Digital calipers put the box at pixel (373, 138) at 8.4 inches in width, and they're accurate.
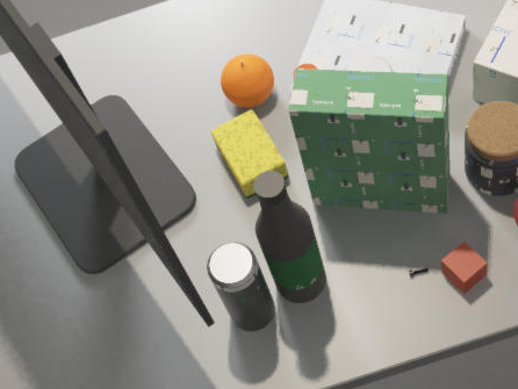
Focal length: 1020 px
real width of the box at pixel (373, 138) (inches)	8.4
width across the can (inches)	2.6
